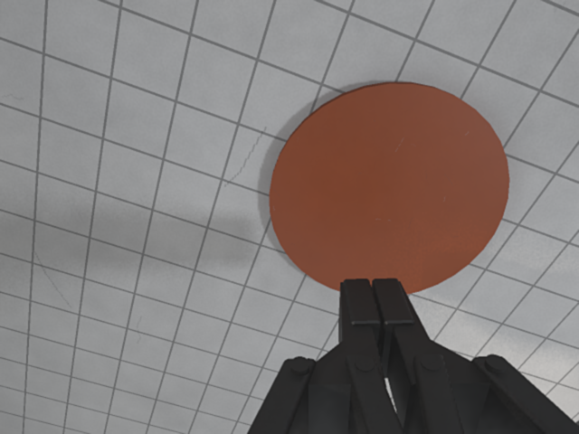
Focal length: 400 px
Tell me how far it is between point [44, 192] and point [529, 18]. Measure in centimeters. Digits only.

18.6

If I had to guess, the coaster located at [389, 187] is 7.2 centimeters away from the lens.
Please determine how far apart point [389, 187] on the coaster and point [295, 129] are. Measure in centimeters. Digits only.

4.1

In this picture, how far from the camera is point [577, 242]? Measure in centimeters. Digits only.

16.3

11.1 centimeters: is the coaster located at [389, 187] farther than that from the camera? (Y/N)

Y

